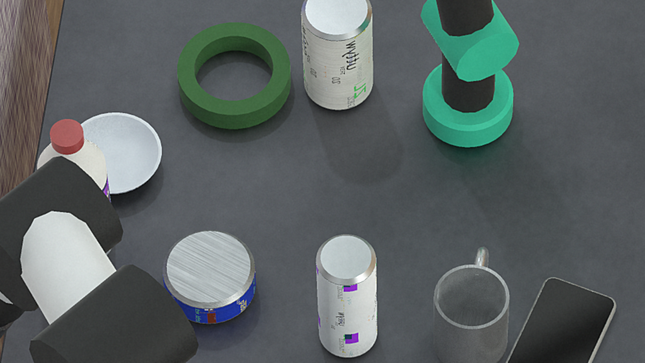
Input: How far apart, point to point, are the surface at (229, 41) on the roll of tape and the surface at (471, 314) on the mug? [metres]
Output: 0.4 meters
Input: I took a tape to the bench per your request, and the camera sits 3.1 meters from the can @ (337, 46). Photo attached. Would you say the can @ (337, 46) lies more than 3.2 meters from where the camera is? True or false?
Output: false
